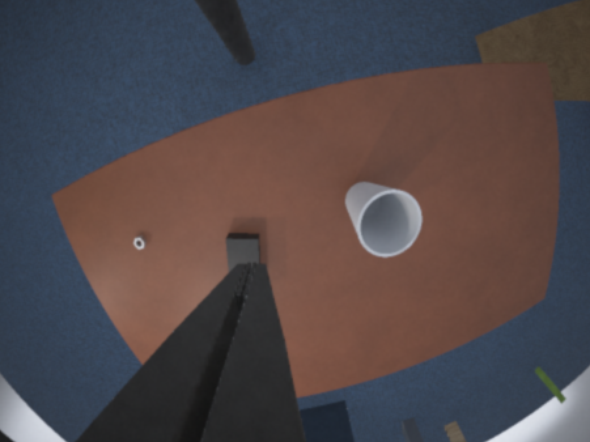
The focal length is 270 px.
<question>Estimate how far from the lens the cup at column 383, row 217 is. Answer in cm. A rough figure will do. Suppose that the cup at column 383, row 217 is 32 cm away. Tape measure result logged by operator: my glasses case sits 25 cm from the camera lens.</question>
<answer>32 cm</answer>
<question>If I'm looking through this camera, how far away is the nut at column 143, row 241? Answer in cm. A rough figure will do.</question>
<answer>34 cm</answer>
